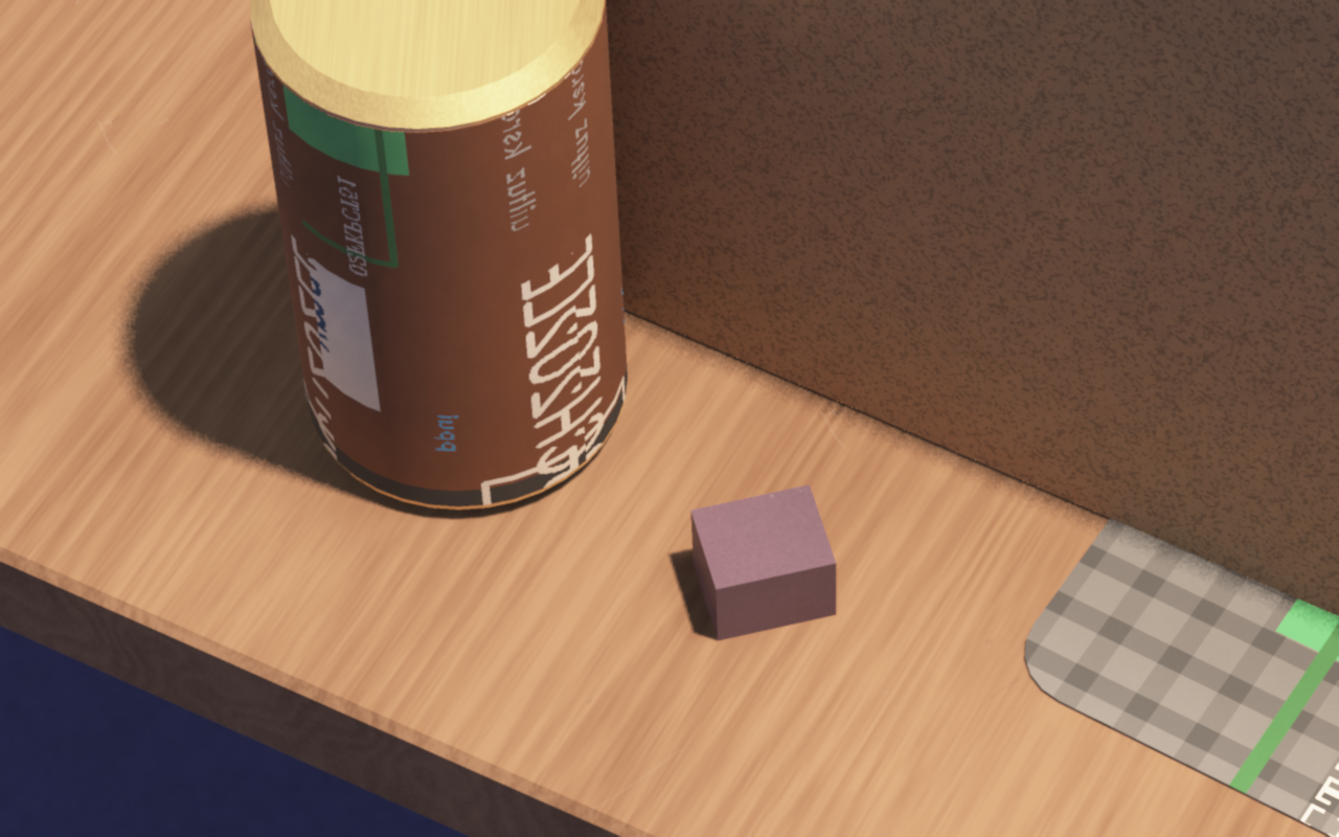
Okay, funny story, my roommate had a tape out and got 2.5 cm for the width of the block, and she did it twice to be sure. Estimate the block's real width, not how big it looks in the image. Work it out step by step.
Actual size ≈ 2.5 cm, as given
No estimate is needed, so the answer is 2.5 cm.
